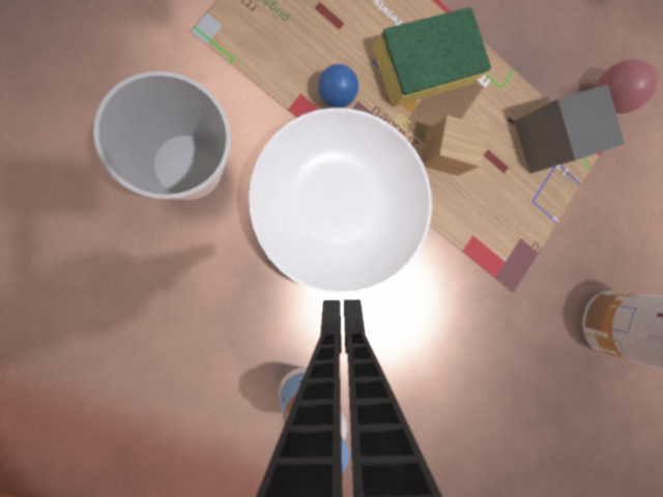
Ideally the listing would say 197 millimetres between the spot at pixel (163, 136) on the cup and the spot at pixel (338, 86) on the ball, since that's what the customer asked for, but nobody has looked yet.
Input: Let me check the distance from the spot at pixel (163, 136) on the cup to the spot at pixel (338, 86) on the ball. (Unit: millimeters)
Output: 163
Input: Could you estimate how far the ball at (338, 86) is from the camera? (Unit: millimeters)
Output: 345
